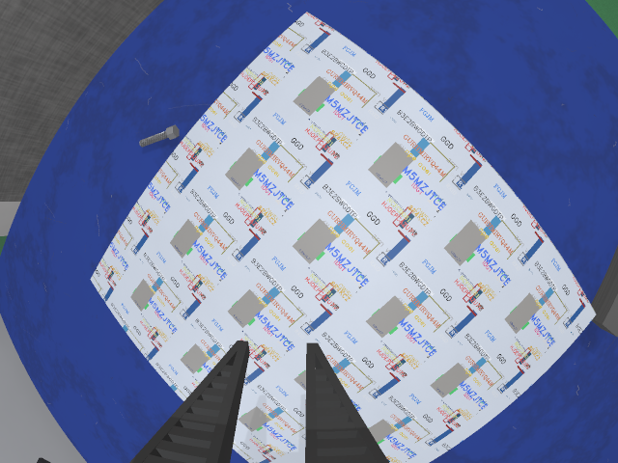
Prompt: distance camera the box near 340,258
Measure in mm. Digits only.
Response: 151

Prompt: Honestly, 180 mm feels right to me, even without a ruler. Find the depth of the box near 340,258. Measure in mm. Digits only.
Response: 151

